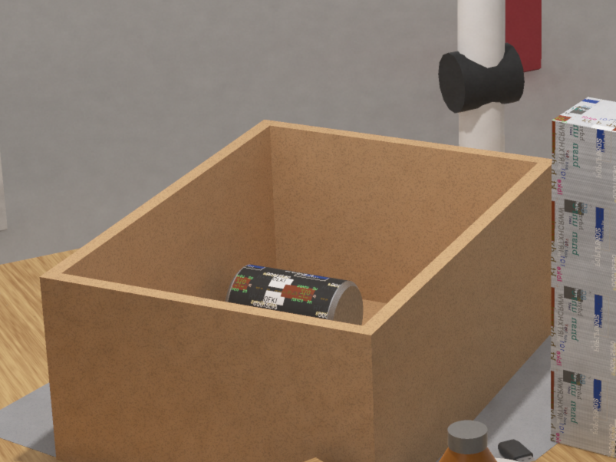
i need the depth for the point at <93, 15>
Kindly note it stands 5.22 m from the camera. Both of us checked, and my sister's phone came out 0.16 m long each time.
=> 5.22 m
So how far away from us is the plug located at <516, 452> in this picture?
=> 1.92 m
